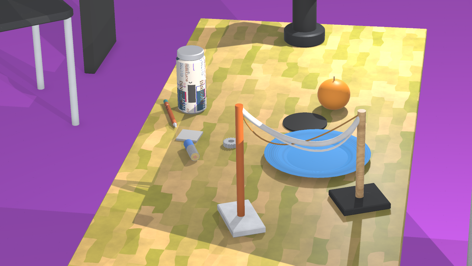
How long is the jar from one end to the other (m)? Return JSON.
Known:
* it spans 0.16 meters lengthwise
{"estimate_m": 0.16}
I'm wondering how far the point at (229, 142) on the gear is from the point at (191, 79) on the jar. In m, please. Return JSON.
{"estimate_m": 0.21}
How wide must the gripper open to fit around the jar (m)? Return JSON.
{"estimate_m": 0.07}
